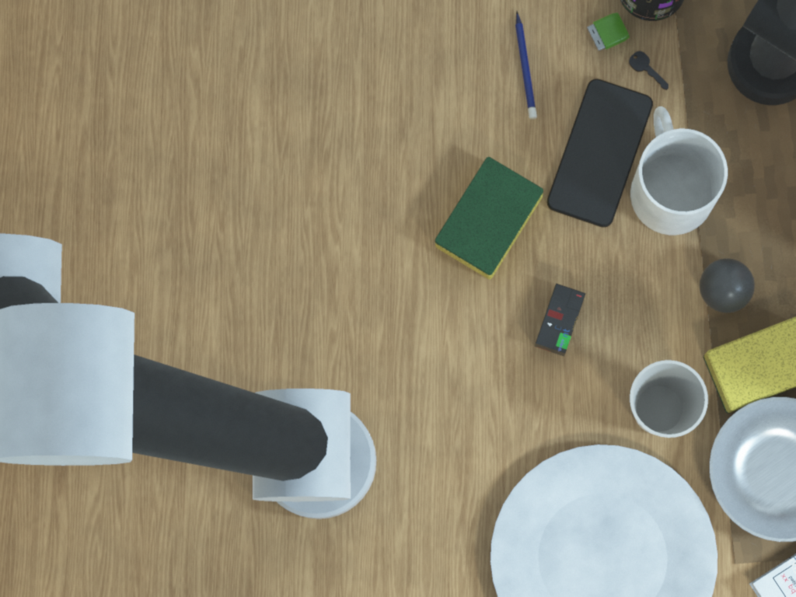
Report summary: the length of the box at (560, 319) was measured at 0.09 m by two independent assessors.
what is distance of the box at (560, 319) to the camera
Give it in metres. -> The camera is 2.51 m from the box at (560, 319).
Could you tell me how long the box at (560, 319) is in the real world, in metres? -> 0.09 m.
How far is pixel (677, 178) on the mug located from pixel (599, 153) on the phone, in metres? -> I get 0.11 m.
